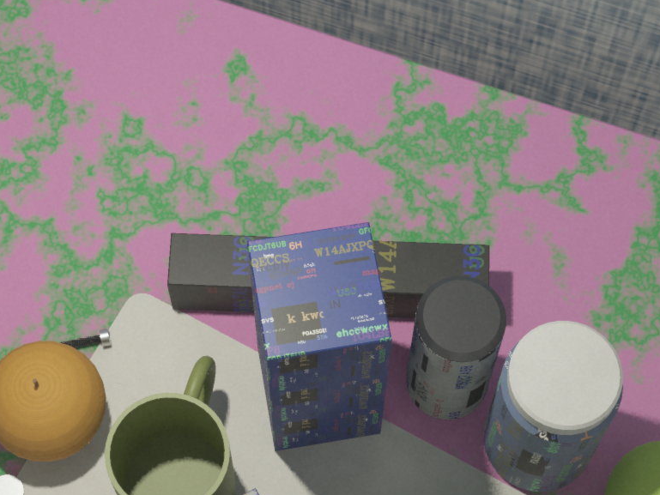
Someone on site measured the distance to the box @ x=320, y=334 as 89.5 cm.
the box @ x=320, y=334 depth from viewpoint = 89.5 cm
